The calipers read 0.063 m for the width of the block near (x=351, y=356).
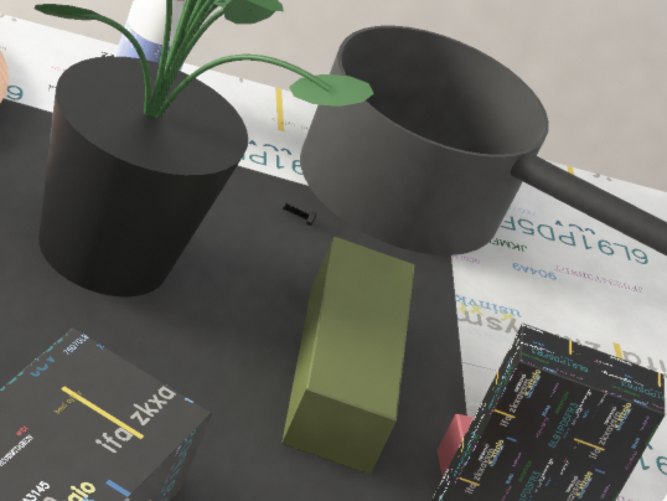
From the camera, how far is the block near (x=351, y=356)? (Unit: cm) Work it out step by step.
True size ≈ 6.3 cm (from the question)
Opposite edges: (300, 345), (402, 364)
Size in pixels = √((402 - 300)² + (364 - 345)²) = 104 px
Focal length ≈ 2050 px
Depth = focal length · true size / size in pixels = 2050 · 6.3 / 104 = 124.2 cm
